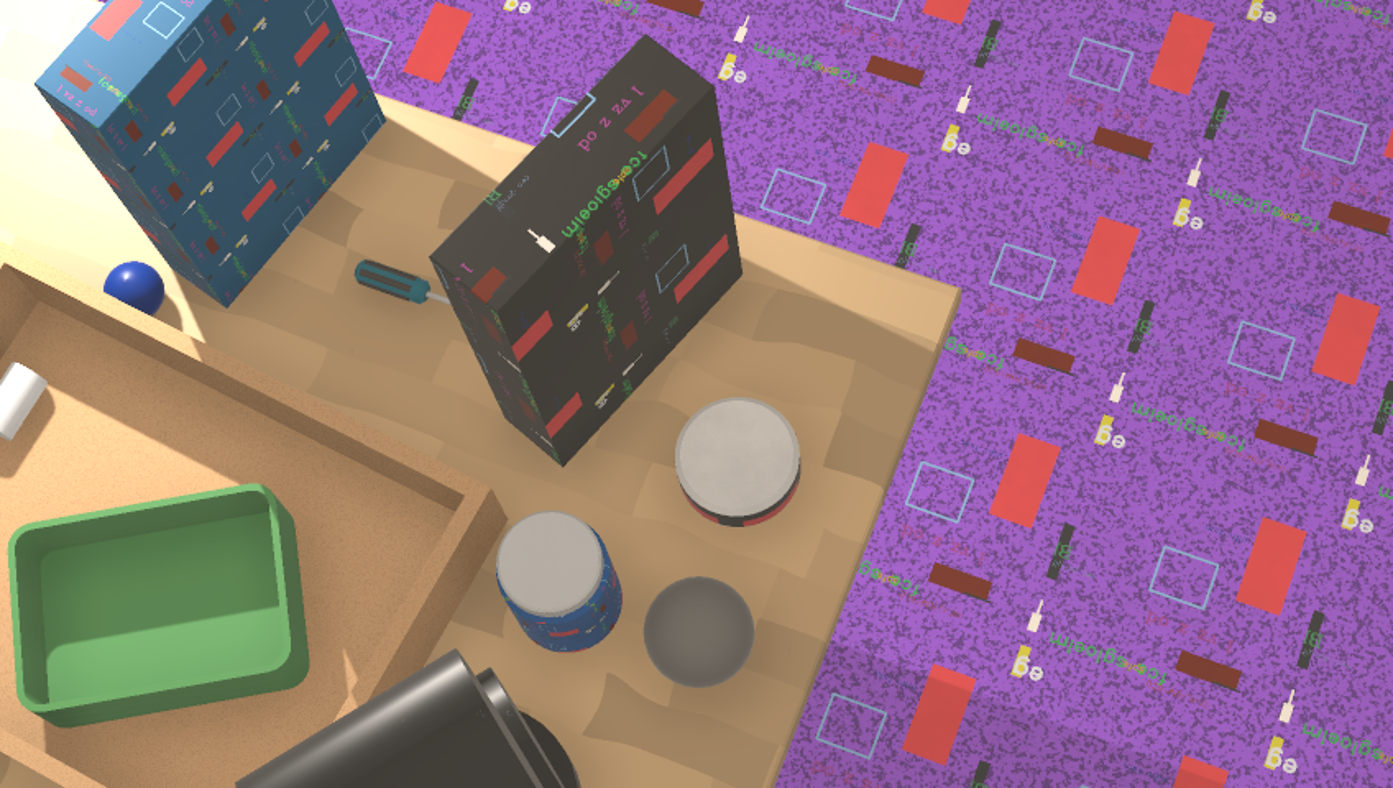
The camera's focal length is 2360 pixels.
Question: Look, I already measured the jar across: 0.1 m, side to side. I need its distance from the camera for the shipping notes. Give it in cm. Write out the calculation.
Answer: Real size = 10.0 cm (your figure)
Endpoints: (510, 606), (608, 557)
Size in pixels = √((608 − 510)² + (606 − 557)²) = 110 px
Distance = focal length × real size ÷ size in pixels = 2360 × 10.0 ÷ 110 = 214.5 cm
